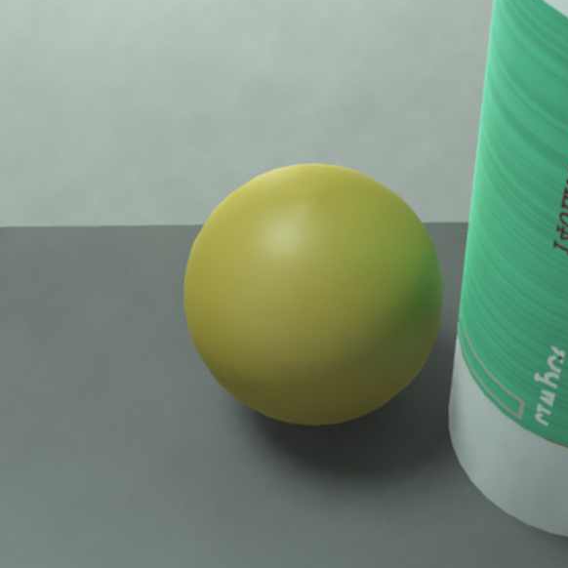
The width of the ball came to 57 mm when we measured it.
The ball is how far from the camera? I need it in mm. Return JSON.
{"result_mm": 216}

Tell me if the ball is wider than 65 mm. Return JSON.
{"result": false}

